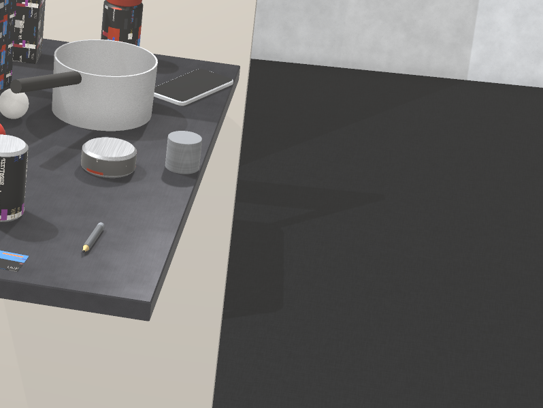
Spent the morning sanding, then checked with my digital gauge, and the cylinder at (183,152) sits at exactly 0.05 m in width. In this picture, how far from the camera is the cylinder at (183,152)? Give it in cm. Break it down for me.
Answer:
Actual size = 5.0 cm (your figure)
Opposite edges: (167, 150), (200, 154)
Apparent size = sqrt((200 - 167)^2 + (154 - 150)^2) = 33 px
Focal length ≈ 2110 px
Distance from the camera = focal length * actual size / apparent size = 2110 * 5.0 / 33 = 319.7 cm
